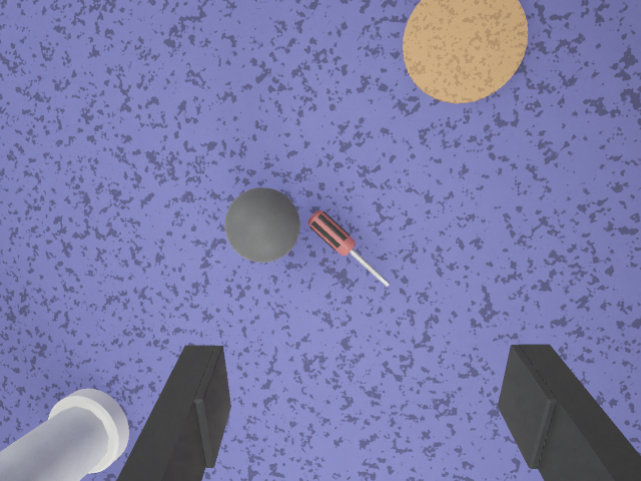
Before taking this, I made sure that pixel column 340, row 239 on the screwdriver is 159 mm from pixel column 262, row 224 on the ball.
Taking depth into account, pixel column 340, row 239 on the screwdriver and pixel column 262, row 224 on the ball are 159 mm apart.
